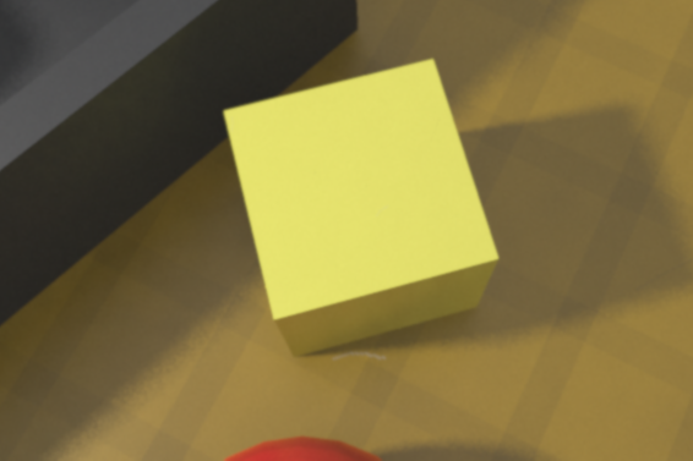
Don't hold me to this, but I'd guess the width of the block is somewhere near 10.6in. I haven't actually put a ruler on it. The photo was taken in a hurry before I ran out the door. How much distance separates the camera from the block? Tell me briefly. Measured from the camera, the block is 9.6in away.
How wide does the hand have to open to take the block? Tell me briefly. Width-wise, the block comes in at 2.2in.
